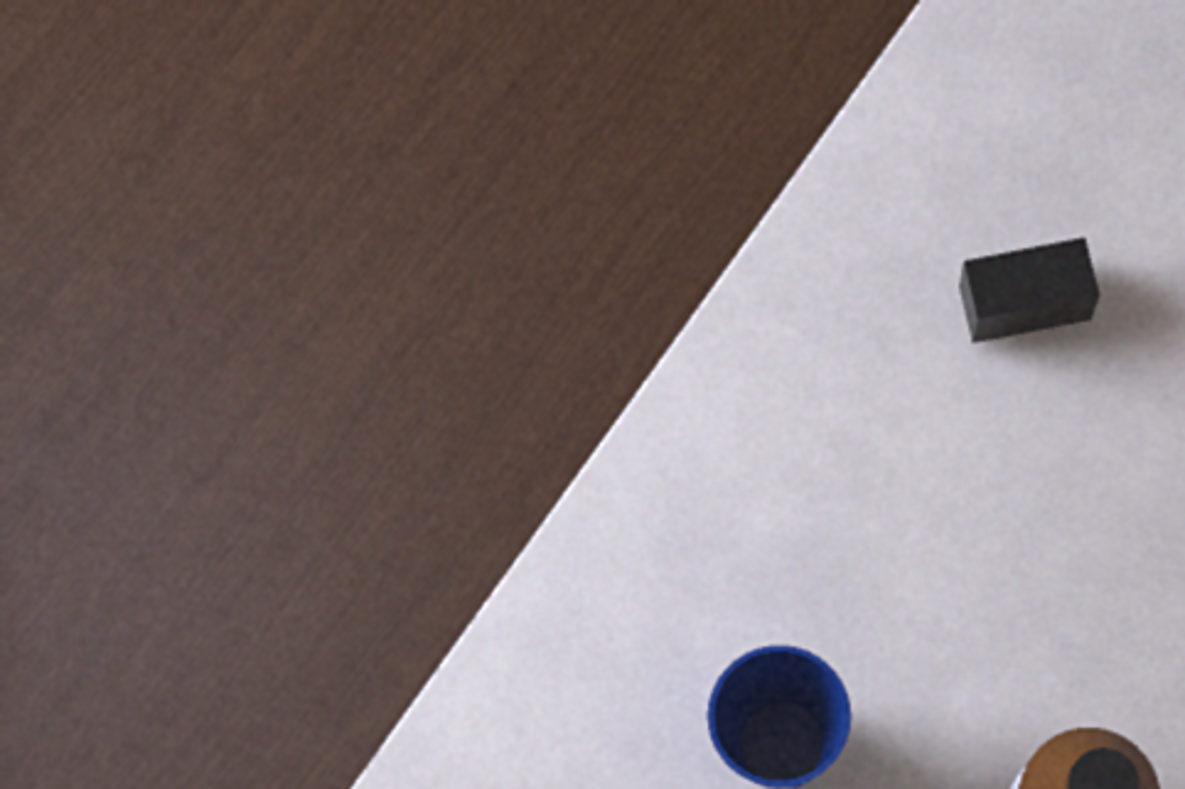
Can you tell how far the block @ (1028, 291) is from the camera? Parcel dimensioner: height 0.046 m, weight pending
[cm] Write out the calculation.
Physical size ≈ 6.8 cm
Edge pixels: (964, 302), (1095, 276)
Size in pixels = sqrt((1095 - 964)^2 + (302 - 276)^2) = 134 px
Focal length ≈ 2060 px
Depth = focal length * physical size / size in pixels = 2060 * 6.8 / 134 = 104.5 cm
